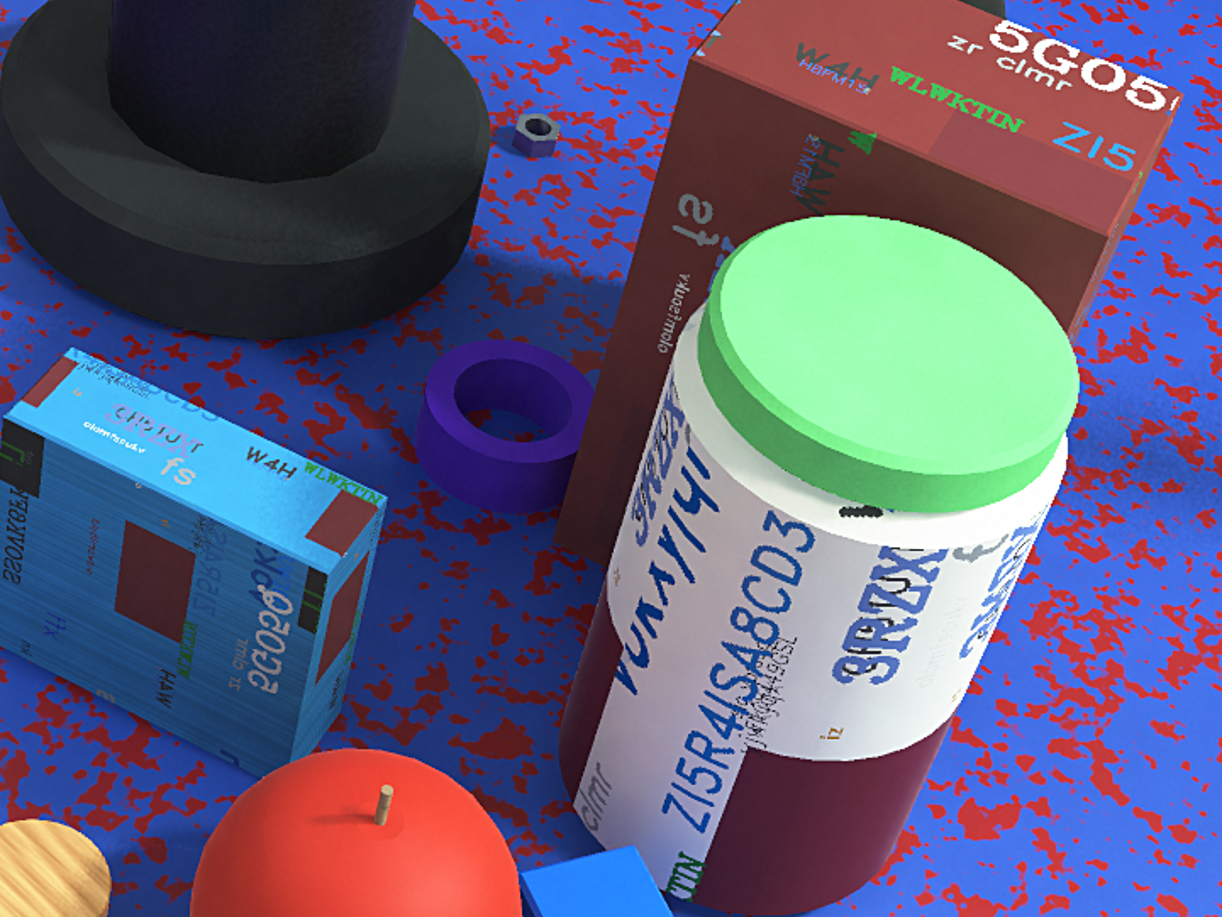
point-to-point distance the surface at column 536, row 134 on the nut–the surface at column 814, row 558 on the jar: 31.5 cm.
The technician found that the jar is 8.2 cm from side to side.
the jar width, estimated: 8.2 cm.
